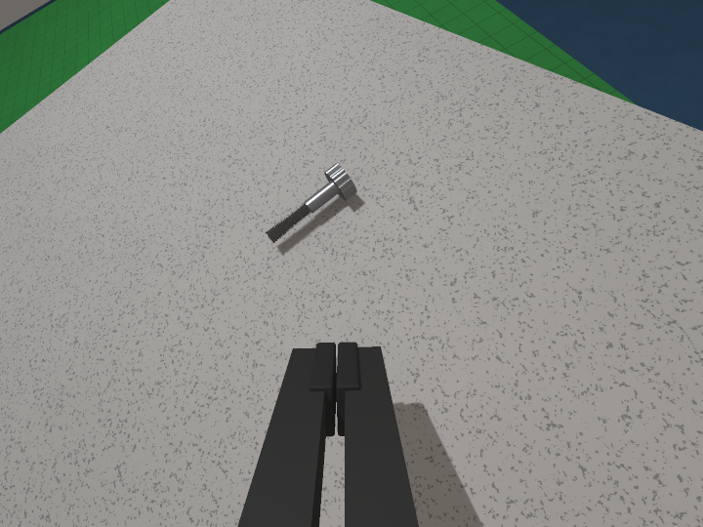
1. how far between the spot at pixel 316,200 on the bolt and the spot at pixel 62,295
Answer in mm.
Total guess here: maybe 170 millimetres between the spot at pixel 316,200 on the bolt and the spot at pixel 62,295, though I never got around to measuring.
It's about 186 millimetres.
